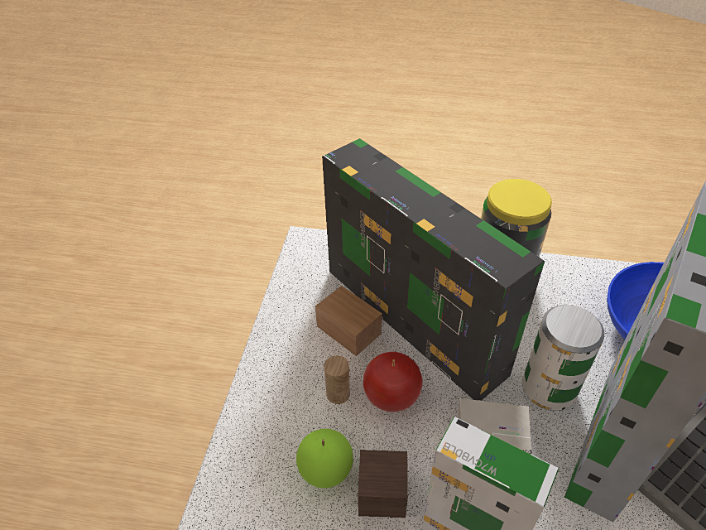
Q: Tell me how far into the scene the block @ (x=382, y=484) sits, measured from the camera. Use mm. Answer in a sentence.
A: The block @ (x=382, y=484) is at a depth of 589 mm.
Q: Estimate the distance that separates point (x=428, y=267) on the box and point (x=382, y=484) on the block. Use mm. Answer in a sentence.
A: A straight line from point (x=428, y=267) on the box to point (x=382, y=484) on the block would be 230 mm long.
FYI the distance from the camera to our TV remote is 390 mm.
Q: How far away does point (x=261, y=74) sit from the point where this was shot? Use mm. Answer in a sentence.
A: Measured from the camera, point (x=261, y=74) is 2756 mm away.
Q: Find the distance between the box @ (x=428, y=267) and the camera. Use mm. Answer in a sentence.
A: Relative to the camera, the box @ (x=428, y=267) sits at a depth of 650 mm.
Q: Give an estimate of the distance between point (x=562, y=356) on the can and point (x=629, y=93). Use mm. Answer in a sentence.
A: The direct distance between point (x=562, y=356) on the can and point (x=629, y=93) works out to 2360 mm.
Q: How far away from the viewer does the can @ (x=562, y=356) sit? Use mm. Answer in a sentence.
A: The range from the camera to the can @ (x=562, y=356) is 623 mm.
